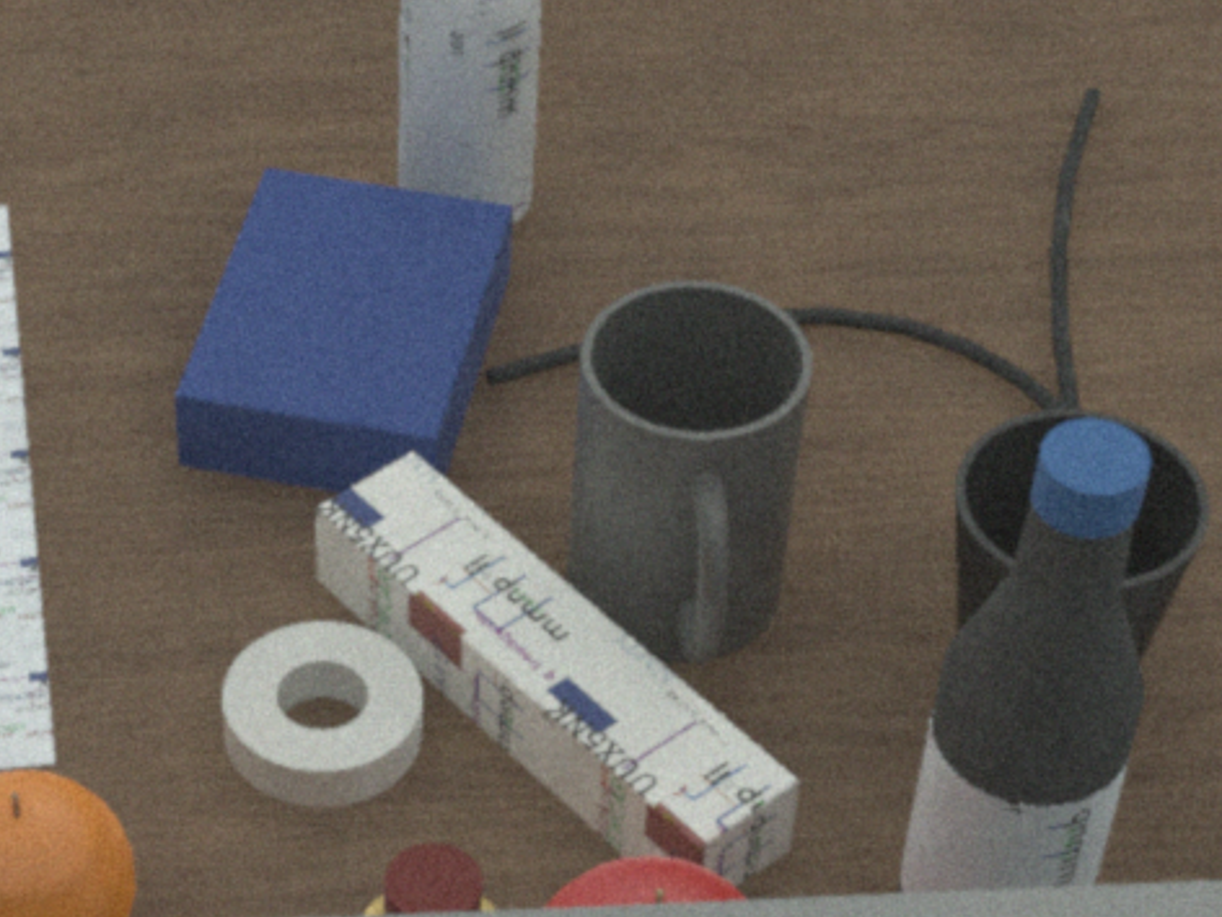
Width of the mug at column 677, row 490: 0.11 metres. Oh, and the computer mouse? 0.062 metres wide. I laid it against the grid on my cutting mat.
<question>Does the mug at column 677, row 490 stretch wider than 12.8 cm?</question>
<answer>Nope</answer>
